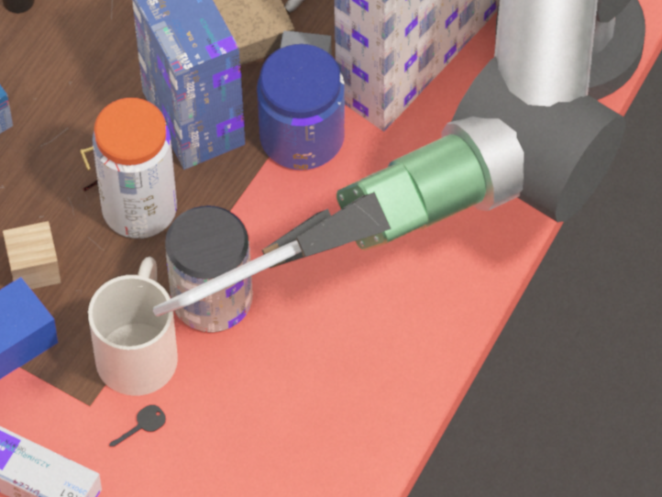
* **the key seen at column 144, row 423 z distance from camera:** 3.12 m
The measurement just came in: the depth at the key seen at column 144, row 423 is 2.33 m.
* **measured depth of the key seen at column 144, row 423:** 2.33 m
